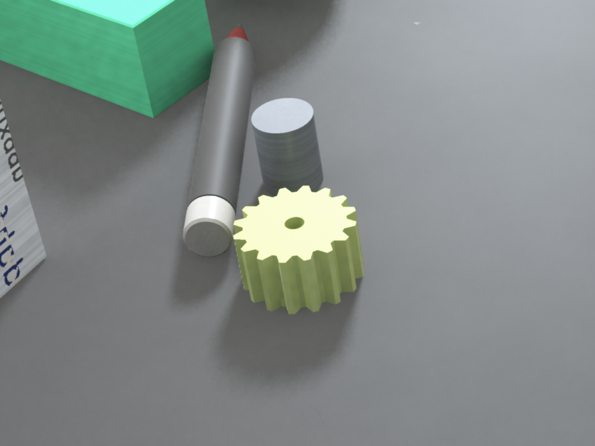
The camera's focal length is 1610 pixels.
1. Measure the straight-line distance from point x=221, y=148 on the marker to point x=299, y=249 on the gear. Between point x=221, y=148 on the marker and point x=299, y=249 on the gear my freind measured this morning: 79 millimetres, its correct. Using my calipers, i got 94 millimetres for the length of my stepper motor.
79 millimetres
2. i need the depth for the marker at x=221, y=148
598 millimetres
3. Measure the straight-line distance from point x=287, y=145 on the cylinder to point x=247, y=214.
40 millimetres
